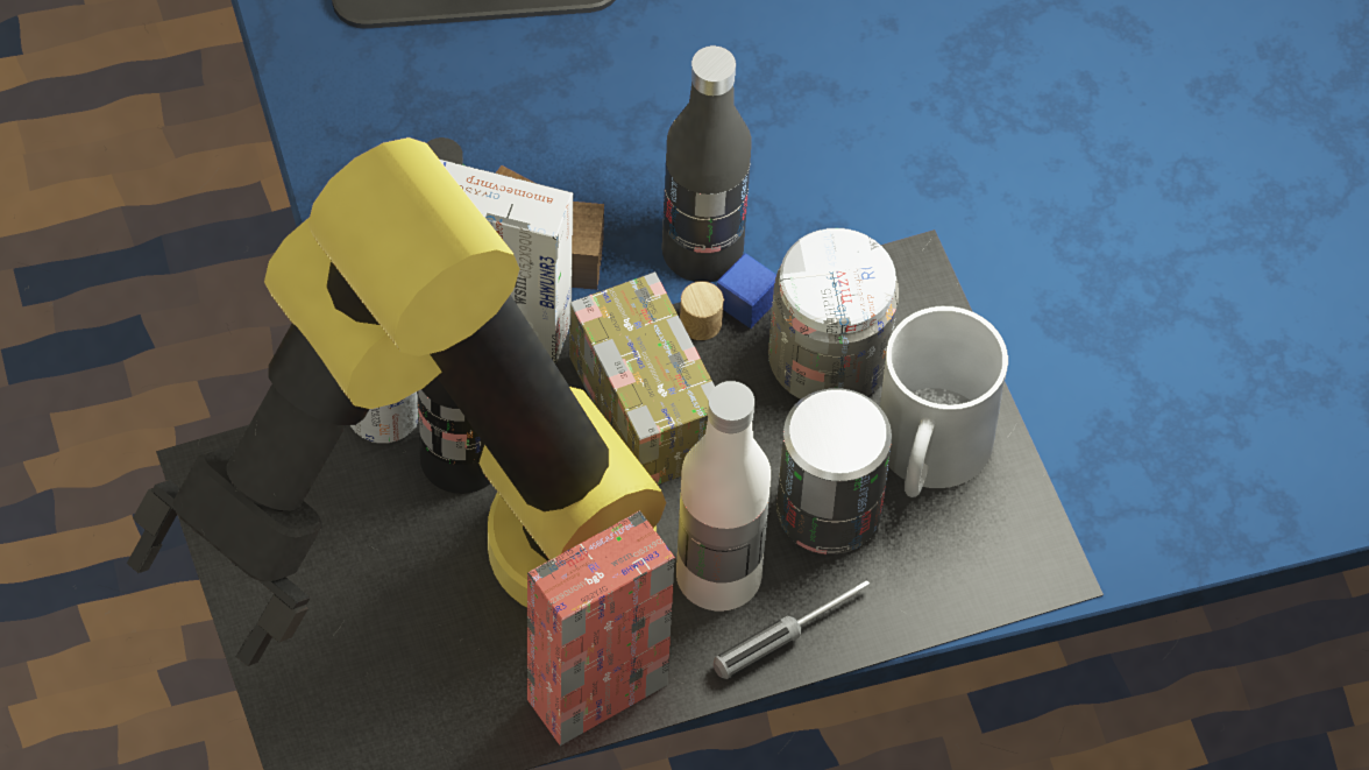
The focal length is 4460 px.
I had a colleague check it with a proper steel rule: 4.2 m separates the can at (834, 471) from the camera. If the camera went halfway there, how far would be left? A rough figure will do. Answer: 2.1 m.
